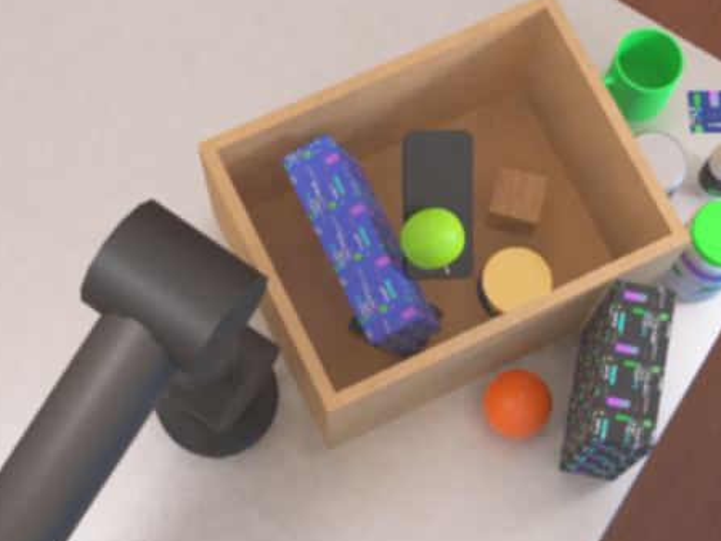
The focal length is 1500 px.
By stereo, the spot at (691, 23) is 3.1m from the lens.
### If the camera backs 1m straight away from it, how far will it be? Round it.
4.1m

